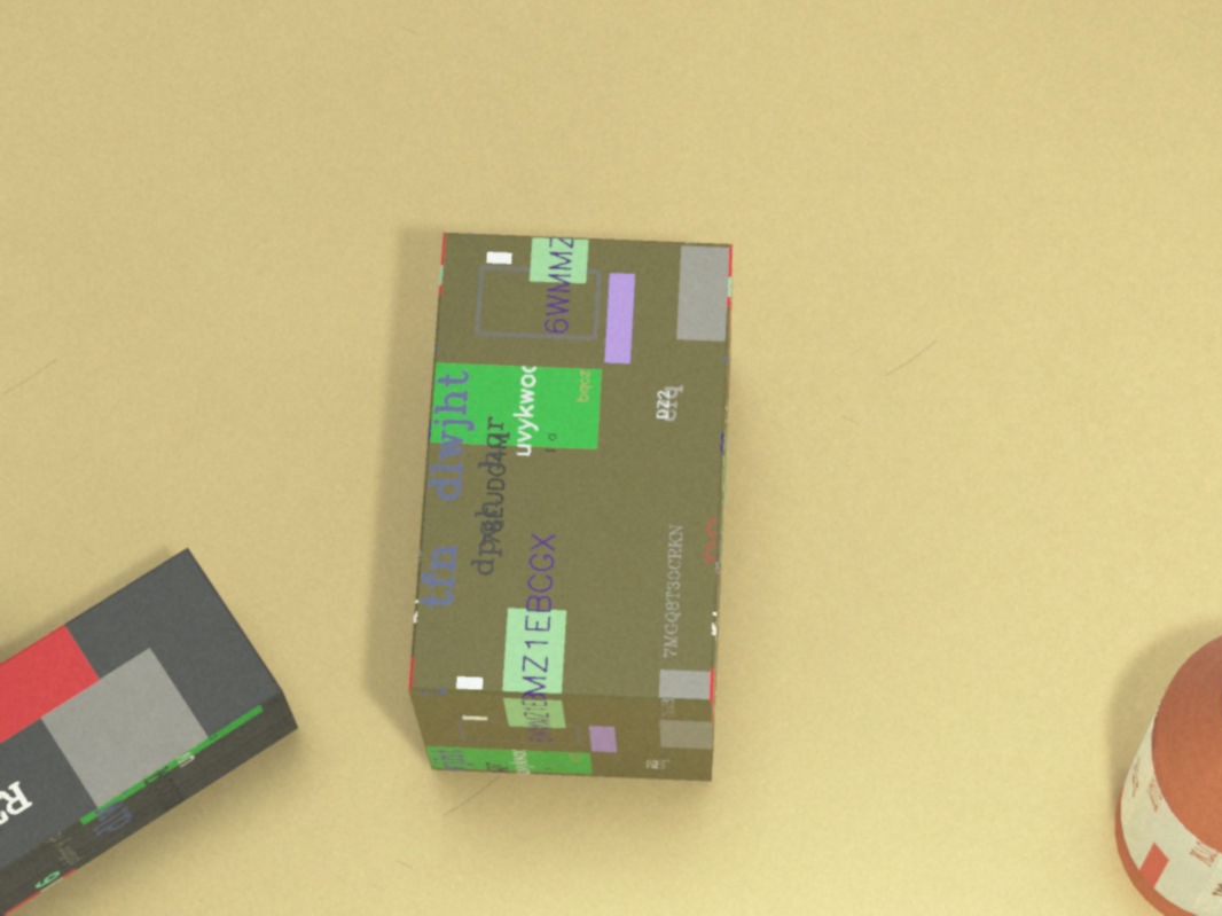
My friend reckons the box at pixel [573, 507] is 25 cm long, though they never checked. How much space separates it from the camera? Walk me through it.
Physical size ≈ 13.4 cm
Edges: (558, 774), (582, 239)
Size in the image = sqrt((582 - 558)^2 + (774 - 239)^2) = 536 px
Focal length ≈ 3420 px
Distance = focal length * physical size / size in the image = 3420 * 13.4 / 536 = 85.5 cm
